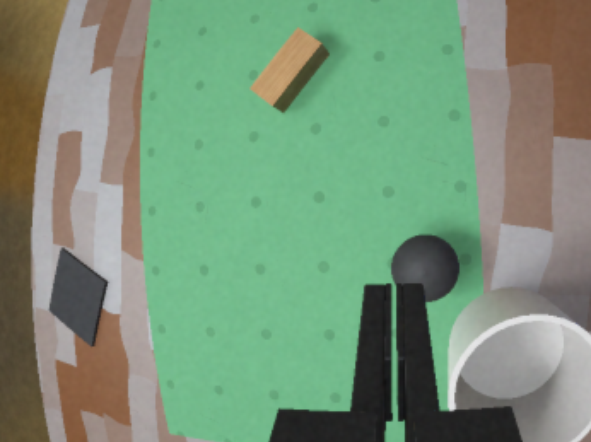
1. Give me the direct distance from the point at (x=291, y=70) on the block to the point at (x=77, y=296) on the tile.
27.6 centimetres.
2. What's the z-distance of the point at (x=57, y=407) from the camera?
39.8 centimetres.
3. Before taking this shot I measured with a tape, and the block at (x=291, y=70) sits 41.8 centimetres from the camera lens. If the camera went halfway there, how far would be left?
20.9 centimetres.
